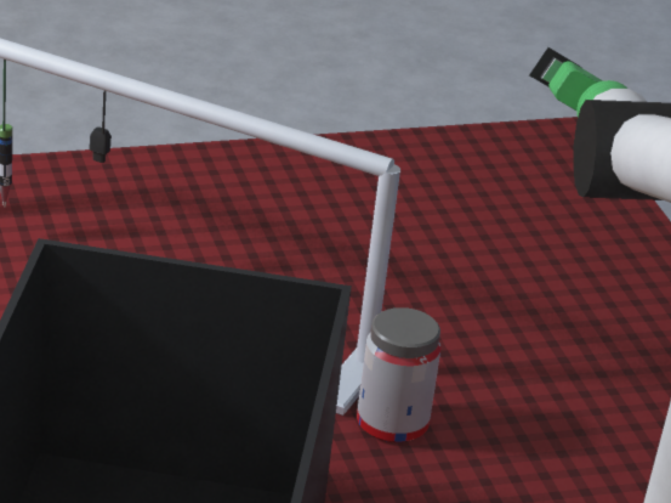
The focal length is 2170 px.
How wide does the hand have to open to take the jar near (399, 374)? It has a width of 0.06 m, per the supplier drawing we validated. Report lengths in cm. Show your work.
Actual size = 6.0 cm (as stated)
There's nothing to calculate: the width is 6.0 cm.
